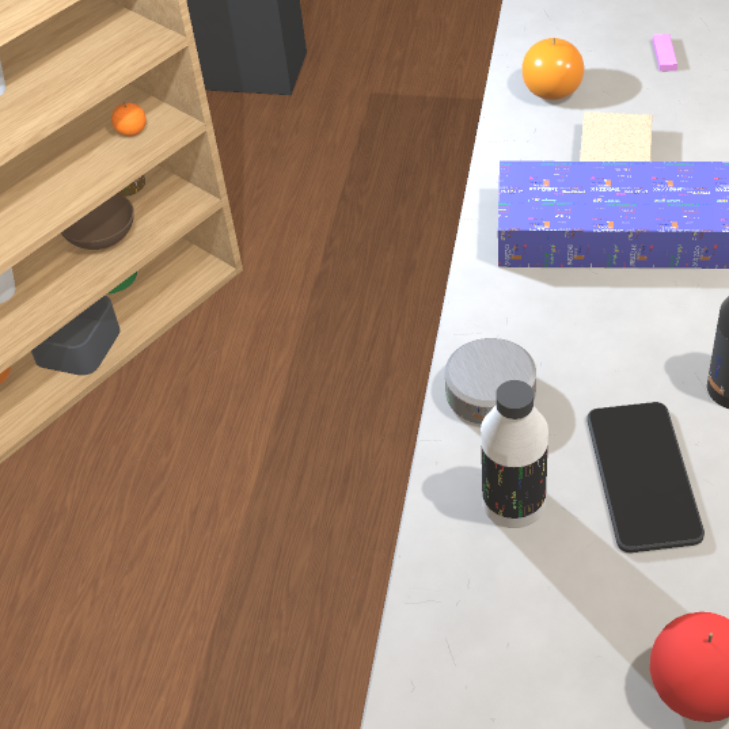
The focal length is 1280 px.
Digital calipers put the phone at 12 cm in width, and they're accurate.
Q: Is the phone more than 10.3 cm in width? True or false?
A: True.
